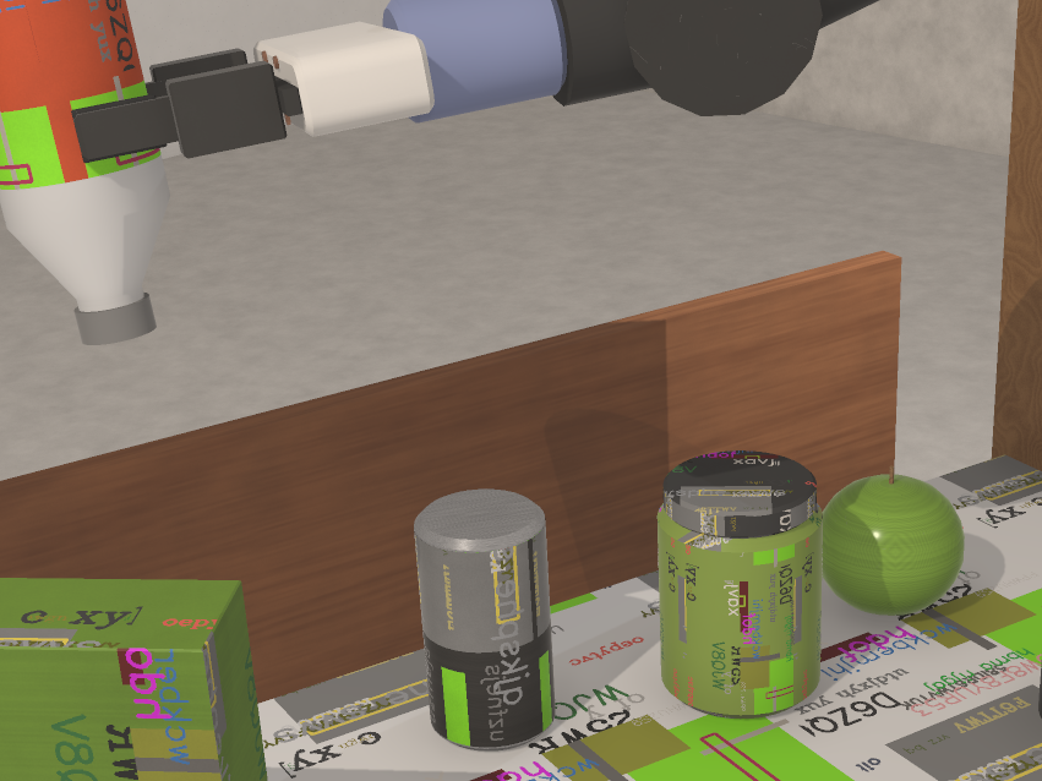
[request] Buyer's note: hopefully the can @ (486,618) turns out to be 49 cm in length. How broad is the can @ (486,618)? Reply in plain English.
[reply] Roughly 6.4 cm.
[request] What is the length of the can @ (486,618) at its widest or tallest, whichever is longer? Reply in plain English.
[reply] Around 13.4 cm long.
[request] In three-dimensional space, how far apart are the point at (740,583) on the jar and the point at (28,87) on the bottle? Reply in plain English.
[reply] approx 43.3 cm
